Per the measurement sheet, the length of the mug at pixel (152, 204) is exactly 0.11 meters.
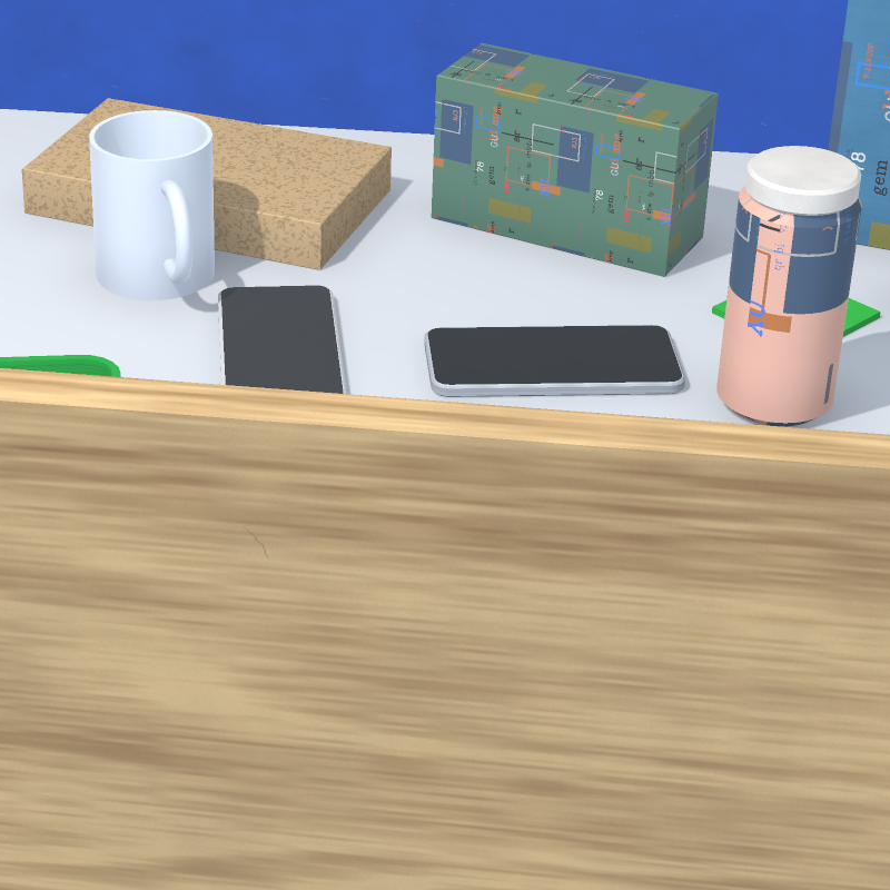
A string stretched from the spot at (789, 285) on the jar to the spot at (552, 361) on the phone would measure 0.14 meters.
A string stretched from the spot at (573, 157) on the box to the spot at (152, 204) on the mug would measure 0.24 meters.
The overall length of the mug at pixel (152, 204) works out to 0.11 meters.
